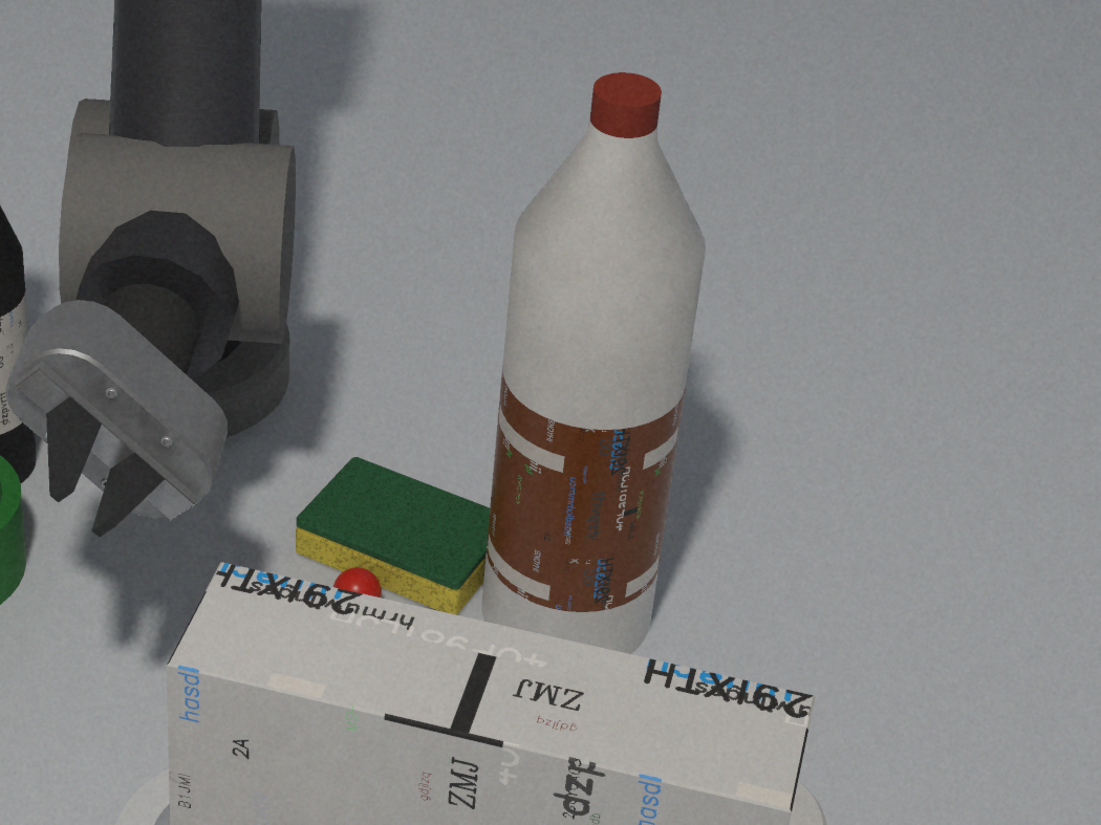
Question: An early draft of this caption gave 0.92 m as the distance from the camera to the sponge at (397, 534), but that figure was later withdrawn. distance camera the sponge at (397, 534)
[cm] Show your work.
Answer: Physical size ~ 10.0 cm
Edges: (313, 501), (484, 567)
Size in the image = sqrt((484 - 313)**2 + (567 - 501)**2) = 183 px
Focal length ~ 2360 px
Distance from the camera = focal length * physical size / size in the image = 2360 * 10.0 / 183 = 129.0 cm
